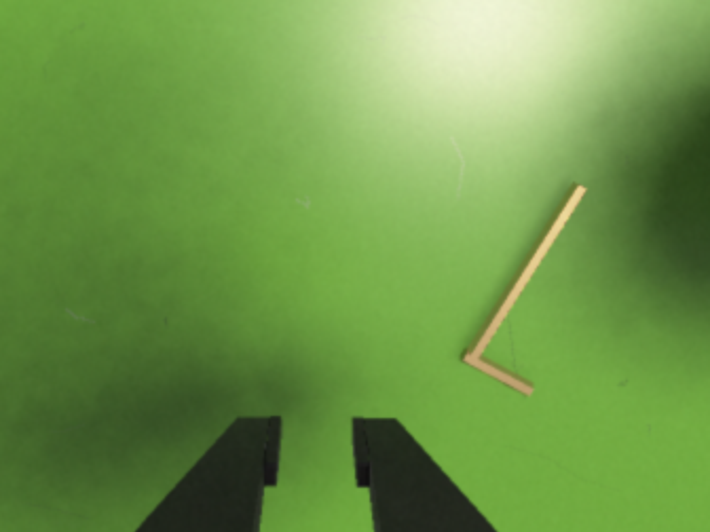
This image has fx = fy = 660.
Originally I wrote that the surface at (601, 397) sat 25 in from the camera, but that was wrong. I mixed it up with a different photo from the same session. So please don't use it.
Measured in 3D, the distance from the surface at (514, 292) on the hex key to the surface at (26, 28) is 5.6 in.
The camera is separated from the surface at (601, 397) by 7.6 in.
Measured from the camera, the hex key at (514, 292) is 7 in away.
